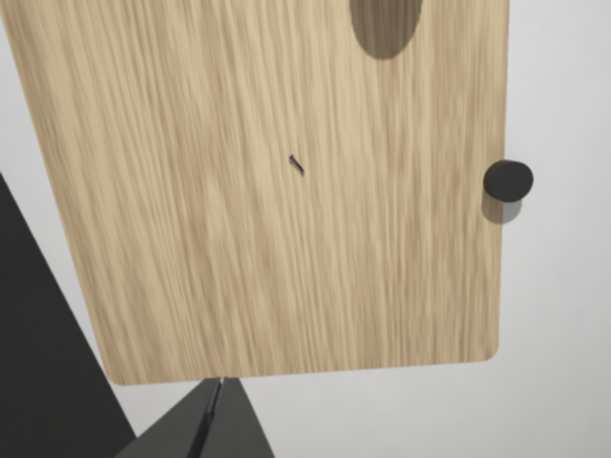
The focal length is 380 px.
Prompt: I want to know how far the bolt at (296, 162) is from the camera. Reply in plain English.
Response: The depth of the bolt at (296, 162) is 337 mm.

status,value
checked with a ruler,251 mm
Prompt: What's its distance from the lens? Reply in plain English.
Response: The z-distance from the camera to the bolt at (296, 162) is 251 mm.

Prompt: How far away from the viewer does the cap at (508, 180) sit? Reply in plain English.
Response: The range from the camera to the cap at (508, 180) is 239 mm.

